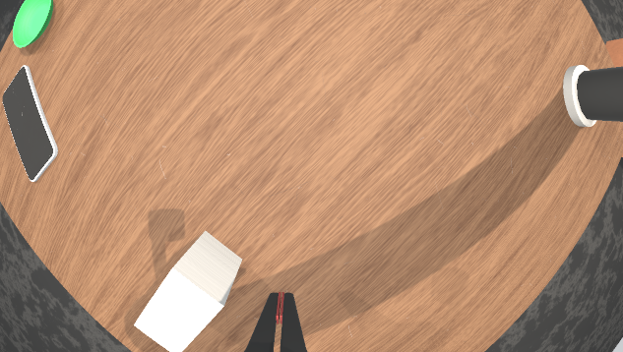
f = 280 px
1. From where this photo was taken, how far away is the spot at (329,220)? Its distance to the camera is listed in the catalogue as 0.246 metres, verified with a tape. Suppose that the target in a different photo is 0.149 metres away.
0.246 metres
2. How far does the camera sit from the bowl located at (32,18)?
0.185 metres
